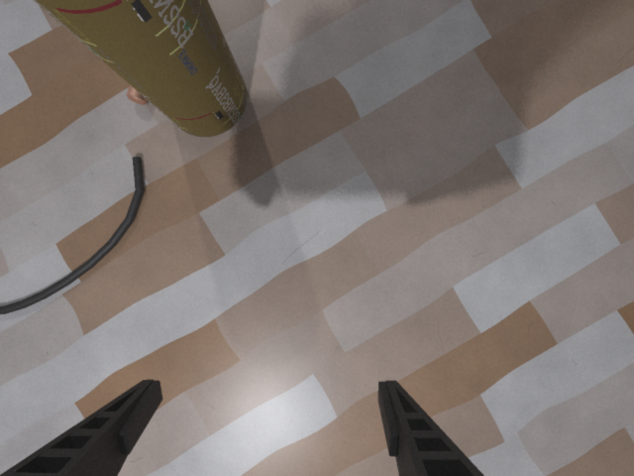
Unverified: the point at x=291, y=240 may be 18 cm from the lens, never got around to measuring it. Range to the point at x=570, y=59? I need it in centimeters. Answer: 22.7 cm
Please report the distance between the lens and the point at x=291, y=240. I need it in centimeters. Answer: 22.4 cm
